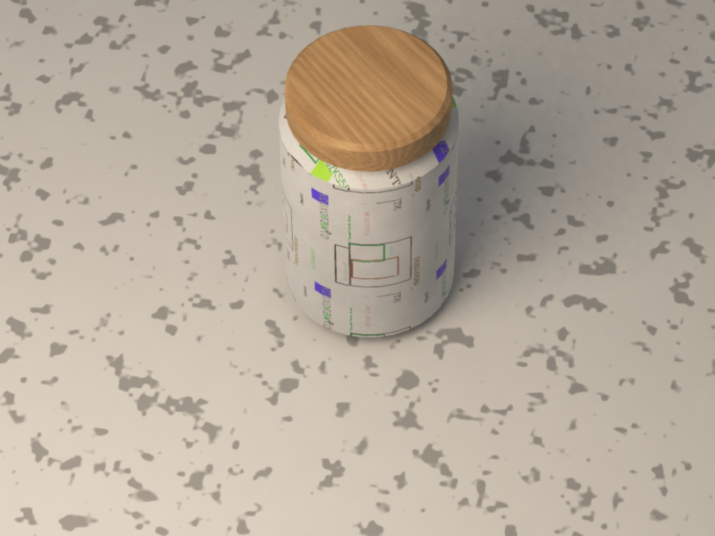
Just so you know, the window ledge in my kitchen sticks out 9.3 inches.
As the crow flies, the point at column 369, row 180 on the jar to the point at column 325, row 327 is 4 inches.
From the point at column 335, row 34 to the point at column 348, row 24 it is 6.4 inches.
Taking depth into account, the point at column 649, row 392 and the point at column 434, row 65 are 6.2 inches apart.
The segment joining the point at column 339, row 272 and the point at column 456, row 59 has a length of 6.3 inches.
